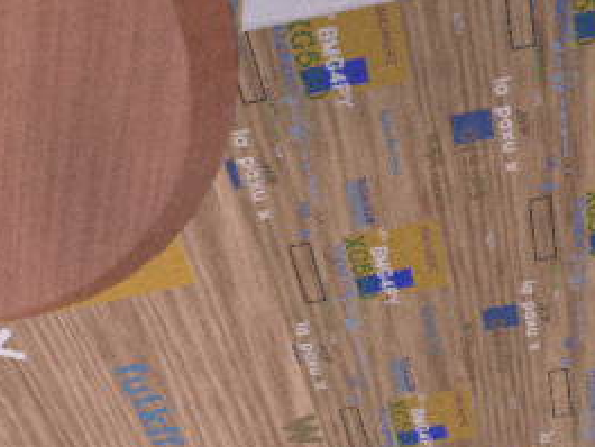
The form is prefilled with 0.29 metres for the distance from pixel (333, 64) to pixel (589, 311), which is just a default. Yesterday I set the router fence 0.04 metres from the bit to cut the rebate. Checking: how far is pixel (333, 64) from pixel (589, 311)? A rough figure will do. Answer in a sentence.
A string stretched from pixel (333, 64) to pixel (589, 311) would measure 0.4 metres.
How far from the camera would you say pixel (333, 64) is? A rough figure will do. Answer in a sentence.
Pixel (333, 64) has a depth from the camera of 0.95 metres.
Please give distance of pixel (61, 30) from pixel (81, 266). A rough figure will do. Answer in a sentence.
The straight-line distance between pixel (61, 30) and pixel (81, 266) is 0.03 metres.
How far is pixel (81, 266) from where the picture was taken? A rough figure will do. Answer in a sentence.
Pixel (81, 266) has a depth from the camera of 0.11 metres.
